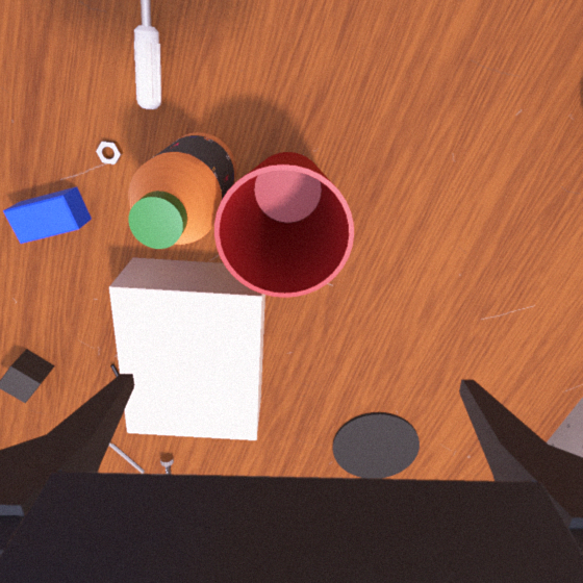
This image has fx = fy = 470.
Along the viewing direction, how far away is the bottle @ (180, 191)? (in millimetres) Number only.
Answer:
275
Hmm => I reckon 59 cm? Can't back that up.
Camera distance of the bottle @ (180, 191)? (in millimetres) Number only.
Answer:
275
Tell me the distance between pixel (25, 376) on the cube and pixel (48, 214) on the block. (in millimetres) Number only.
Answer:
166
